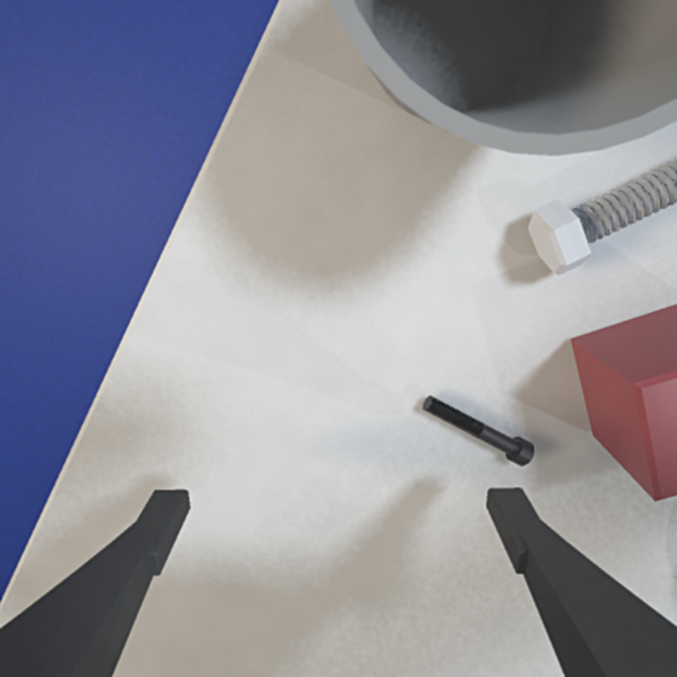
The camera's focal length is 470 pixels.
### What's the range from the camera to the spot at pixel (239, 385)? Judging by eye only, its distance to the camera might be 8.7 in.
6.6 in

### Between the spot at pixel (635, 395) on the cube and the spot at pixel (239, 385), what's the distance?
4.8 in

